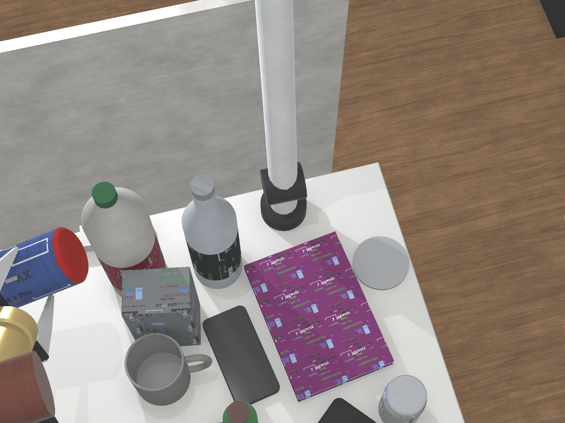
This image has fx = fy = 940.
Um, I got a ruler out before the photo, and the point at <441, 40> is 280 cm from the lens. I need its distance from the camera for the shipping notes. 280 cm
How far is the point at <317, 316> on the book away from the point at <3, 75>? 63 cm
